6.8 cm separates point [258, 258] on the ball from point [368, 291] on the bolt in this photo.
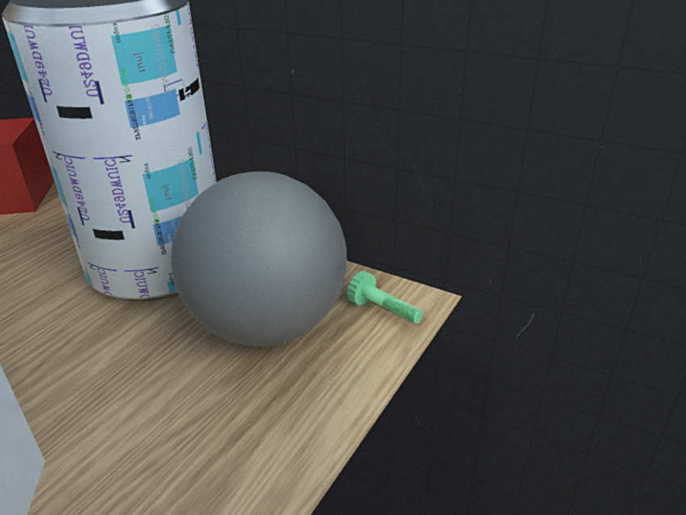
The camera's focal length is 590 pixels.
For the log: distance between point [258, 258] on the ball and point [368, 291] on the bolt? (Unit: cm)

I get 6.8 cm.

